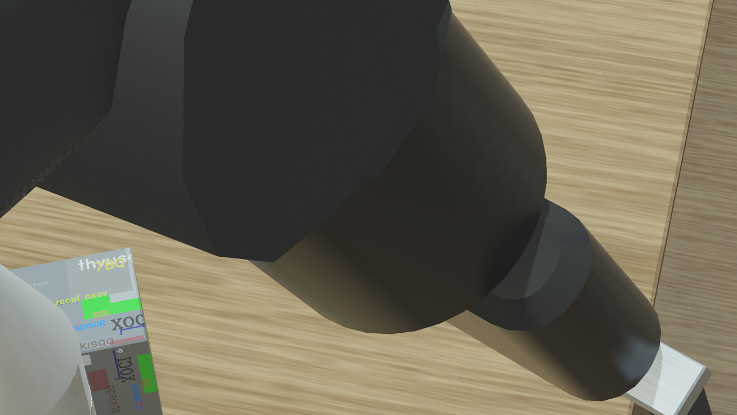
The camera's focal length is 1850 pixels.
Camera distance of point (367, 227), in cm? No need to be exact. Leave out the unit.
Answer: 33
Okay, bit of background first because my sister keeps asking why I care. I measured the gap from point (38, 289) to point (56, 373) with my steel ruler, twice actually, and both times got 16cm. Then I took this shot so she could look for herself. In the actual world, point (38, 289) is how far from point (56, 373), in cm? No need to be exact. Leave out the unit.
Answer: 16
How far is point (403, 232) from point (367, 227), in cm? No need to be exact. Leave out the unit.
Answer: 1
